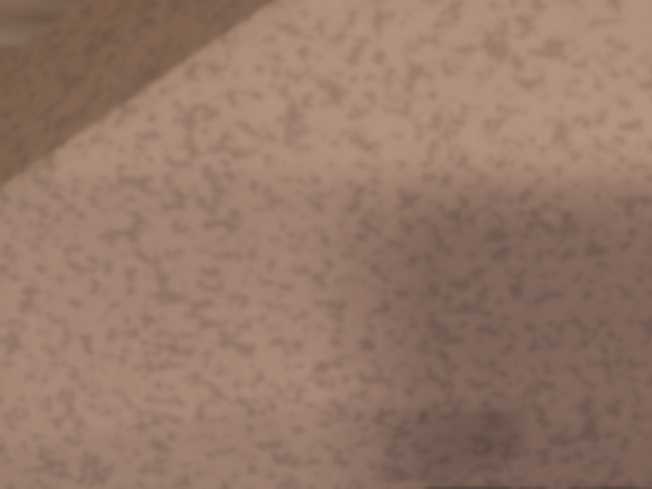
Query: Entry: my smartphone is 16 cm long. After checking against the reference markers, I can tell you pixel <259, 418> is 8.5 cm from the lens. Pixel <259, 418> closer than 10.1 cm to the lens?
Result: Yes
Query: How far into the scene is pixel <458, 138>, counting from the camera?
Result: 7.2 cm
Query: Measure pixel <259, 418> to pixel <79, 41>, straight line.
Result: 2 cm
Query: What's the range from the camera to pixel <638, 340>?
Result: 7.9 cm
